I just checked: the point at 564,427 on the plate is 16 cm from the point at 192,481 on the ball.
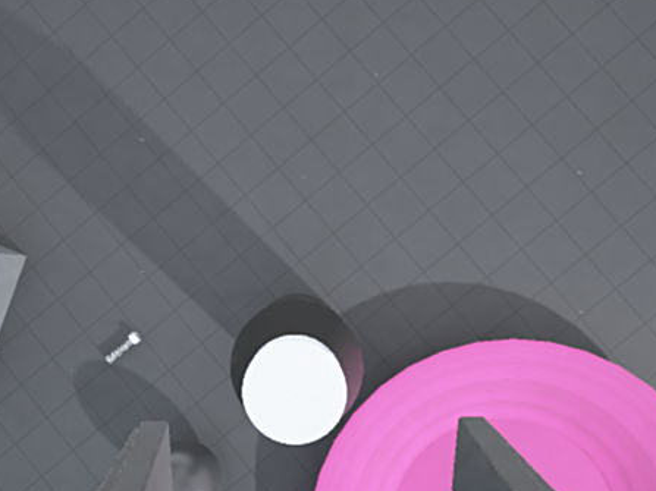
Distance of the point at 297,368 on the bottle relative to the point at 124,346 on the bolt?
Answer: 13.2 cm
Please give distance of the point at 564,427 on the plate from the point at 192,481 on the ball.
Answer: 16 cm
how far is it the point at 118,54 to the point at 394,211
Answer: 14.8 cm
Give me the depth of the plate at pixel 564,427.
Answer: 22.4 cm
